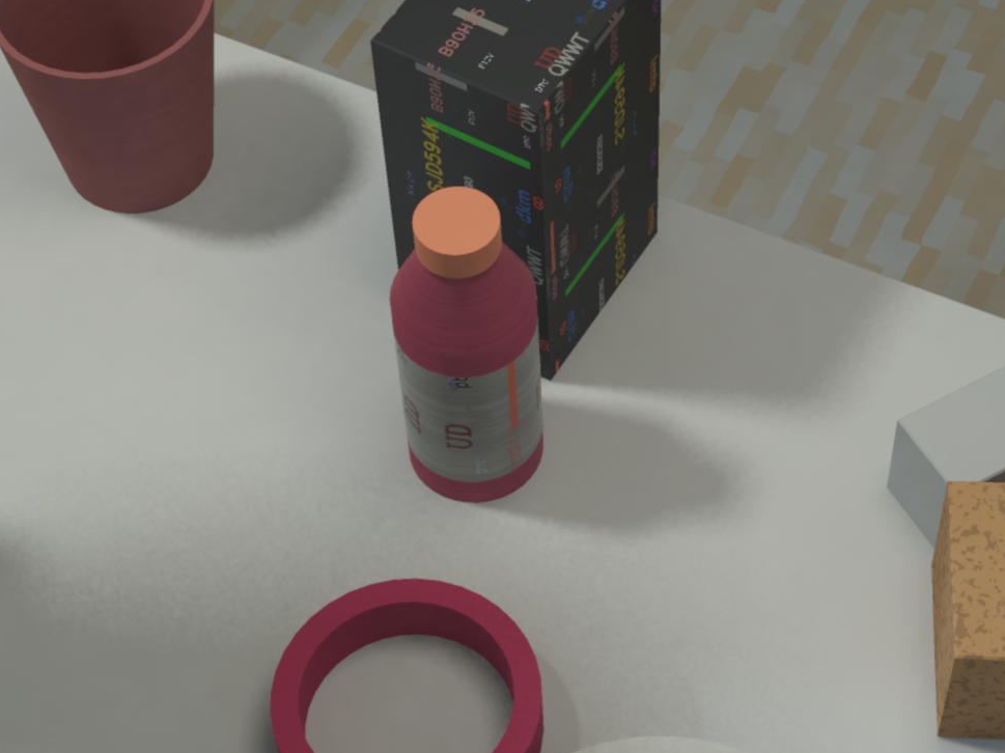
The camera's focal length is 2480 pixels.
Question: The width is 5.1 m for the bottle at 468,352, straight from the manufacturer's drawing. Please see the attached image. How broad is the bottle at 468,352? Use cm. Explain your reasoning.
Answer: 5.1 m can't be right, so I'll go by the picture.
Distance from the camera ~ 88.6 cm
Edge pixels: (396, 353), (538, 336)
Span in pixels = sqrt((538 - 396)**2 + (353 - 336)**2) = 143 px
Real span = distance from the camera * span in pixels / focal length = 88.6 * 143 / 2480 = 5.1 cm
